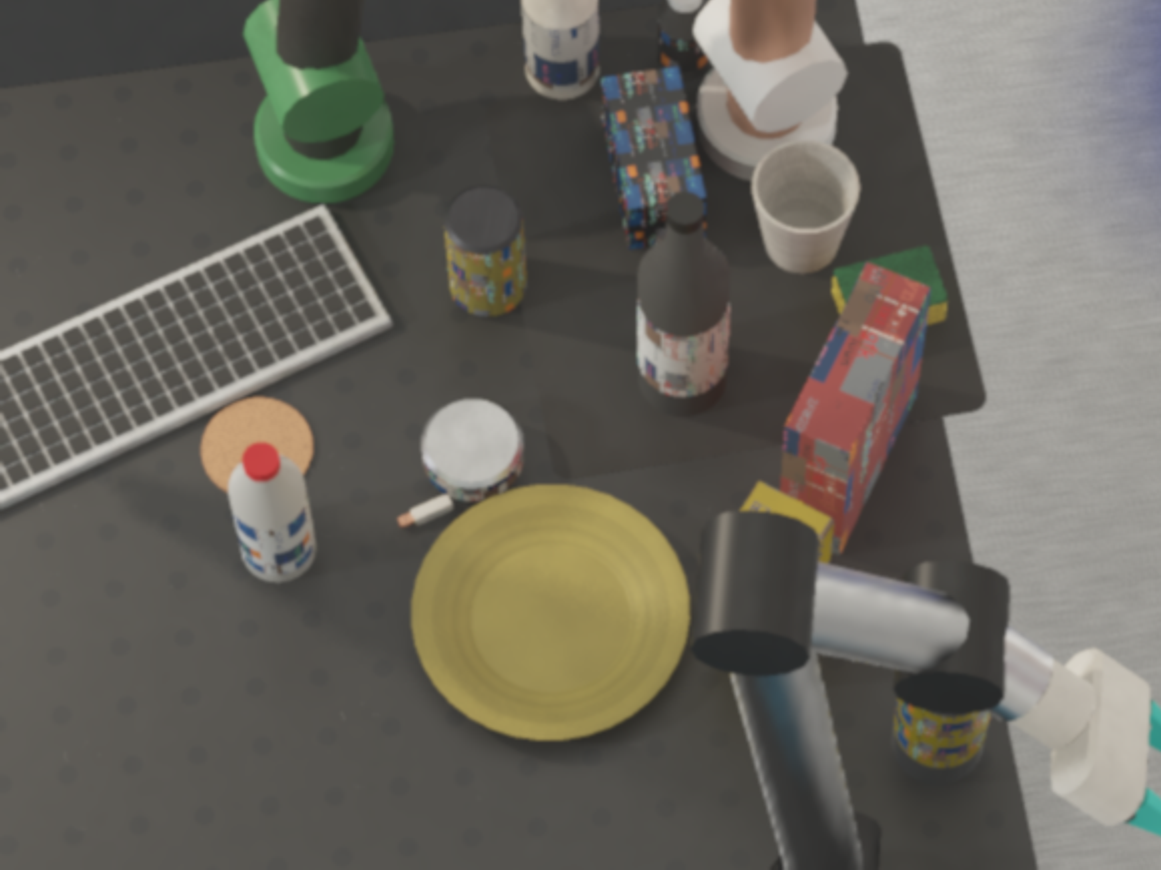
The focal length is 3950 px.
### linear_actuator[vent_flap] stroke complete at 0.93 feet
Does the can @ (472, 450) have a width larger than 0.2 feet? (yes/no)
yes

